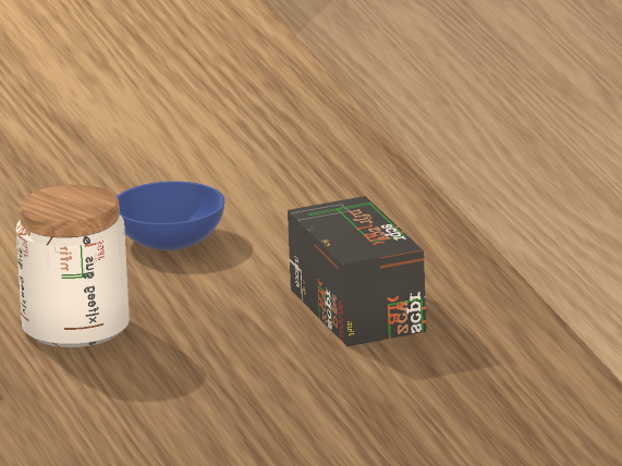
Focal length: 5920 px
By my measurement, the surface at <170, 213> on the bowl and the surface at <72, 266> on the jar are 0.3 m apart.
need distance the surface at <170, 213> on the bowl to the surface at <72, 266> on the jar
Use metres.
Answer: 0.3 m.
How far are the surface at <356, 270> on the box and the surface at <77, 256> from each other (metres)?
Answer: 0.25 m.
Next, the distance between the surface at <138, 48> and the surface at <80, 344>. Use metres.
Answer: 0.75 m.
